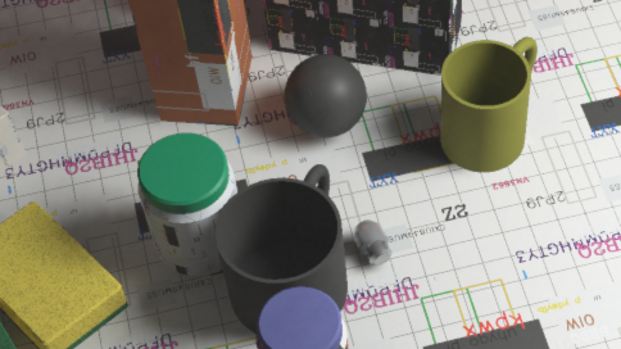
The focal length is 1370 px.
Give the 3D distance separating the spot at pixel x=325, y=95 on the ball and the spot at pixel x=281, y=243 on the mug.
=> 12.1 centimetres
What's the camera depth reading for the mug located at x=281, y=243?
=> 106.6 centimetres
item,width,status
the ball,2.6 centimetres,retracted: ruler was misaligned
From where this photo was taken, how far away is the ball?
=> 107 centimetres
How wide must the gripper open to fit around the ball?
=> 6.6 centimetres
